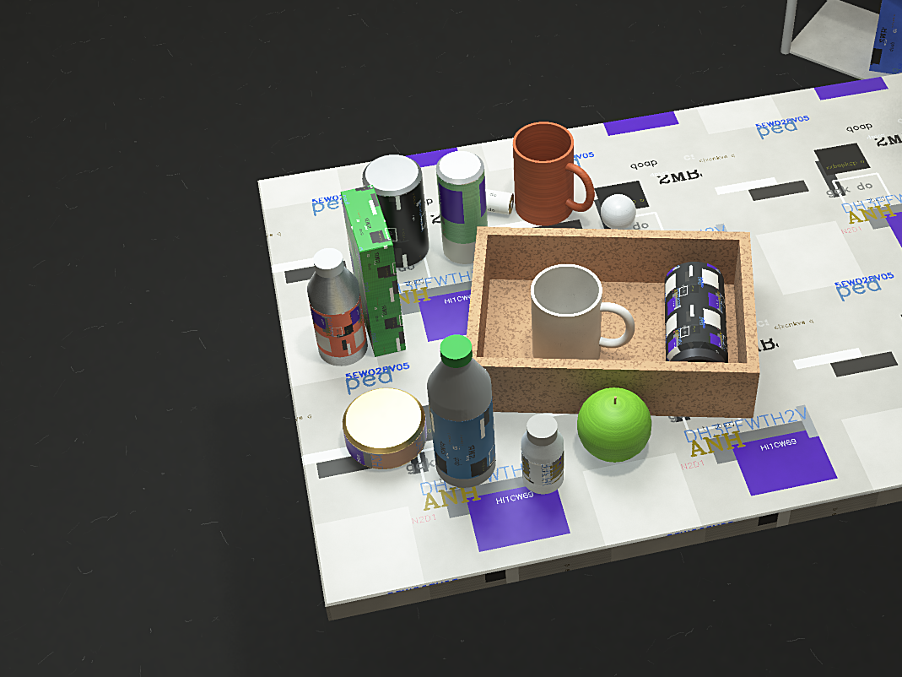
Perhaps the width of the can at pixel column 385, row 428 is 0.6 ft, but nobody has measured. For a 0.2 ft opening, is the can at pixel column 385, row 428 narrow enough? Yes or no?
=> No
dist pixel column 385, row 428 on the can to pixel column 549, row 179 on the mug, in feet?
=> Roughly 1.2 ft.
